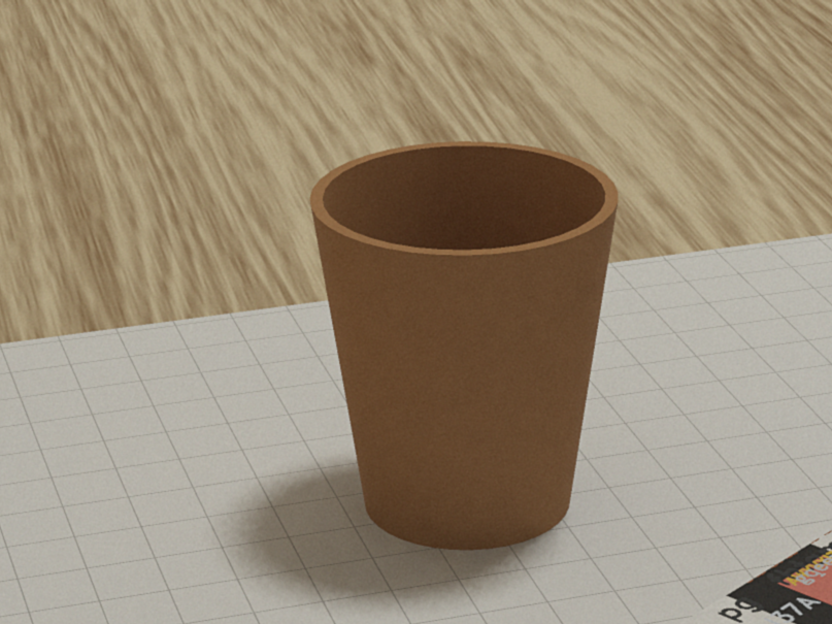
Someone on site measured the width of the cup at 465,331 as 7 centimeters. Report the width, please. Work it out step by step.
Real size = 7.0 cm (given)
There's nothing to calculate: the width is 7.0 cm.
